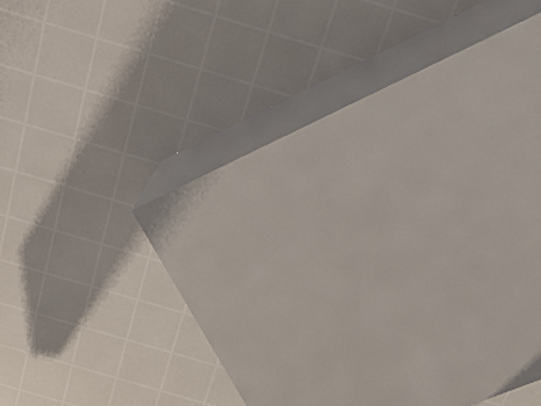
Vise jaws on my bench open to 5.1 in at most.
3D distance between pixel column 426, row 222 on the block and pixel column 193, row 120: 1.6 in.
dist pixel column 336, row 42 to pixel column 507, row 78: 1.2 in.
